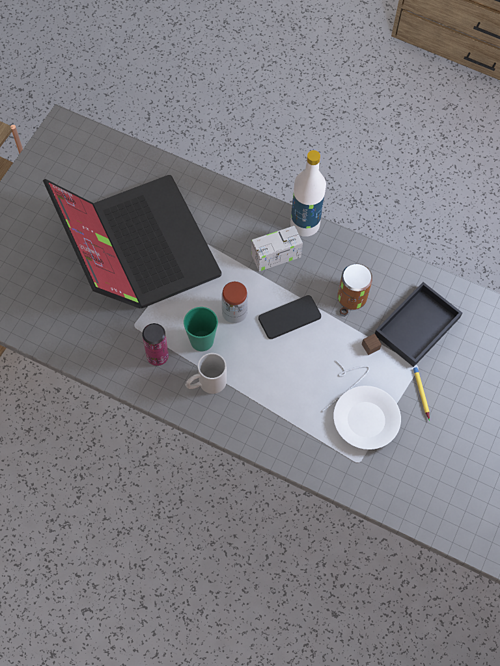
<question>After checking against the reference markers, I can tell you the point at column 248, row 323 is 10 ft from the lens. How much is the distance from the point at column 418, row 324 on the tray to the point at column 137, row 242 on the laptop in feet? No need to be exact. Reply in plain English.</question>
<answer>It comes to 3 ft.</answer>
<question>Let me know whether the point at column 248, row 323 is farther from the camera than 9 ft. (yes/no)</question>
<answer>yes</answer>
